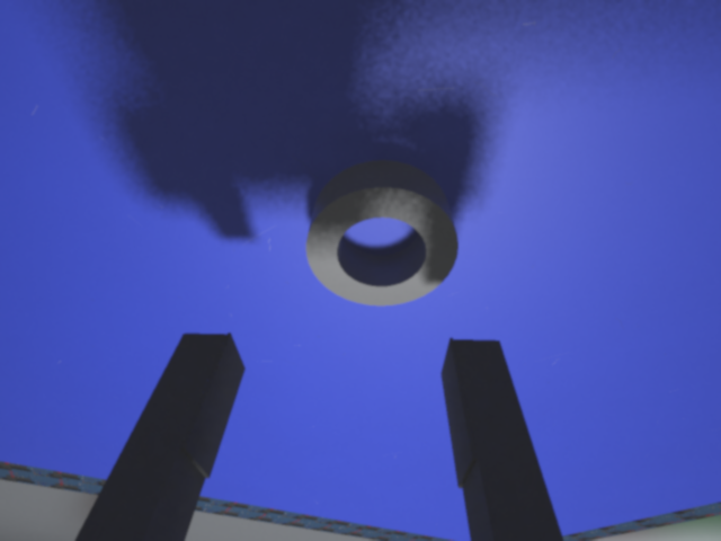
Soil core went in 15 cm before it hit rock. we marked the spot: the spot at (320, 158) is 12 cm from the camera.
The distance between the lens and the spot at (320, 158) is 12 cm.
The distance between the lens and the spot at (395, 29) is 9 cm.
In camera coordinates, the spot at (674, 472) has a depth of 30 cm.
